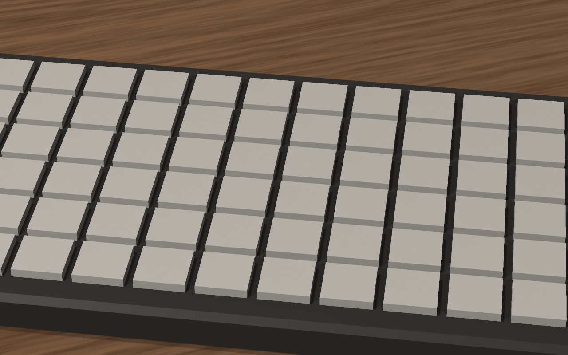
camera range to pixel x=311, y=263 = 47.9 cm
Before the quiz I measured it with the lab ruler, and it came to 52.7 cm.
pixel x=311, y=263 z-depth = 52.7 cm
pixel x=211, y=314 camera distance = 51.3 cm
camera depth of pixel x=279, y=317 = 51.1 cm
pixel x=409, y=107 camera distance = 59.8 cm
